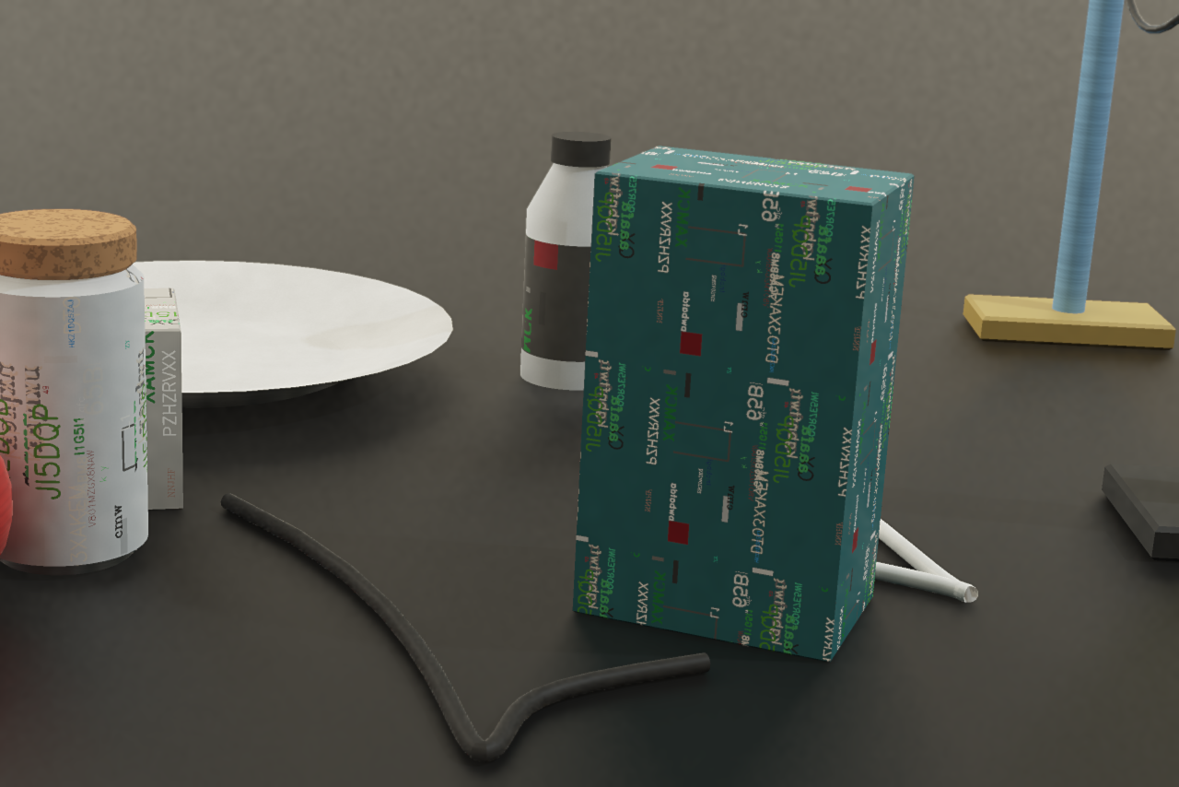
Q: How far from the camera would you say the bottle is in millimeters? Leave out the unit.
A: 965
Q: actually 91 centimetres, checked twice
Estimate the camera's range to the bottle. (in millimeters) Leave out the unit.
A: 910
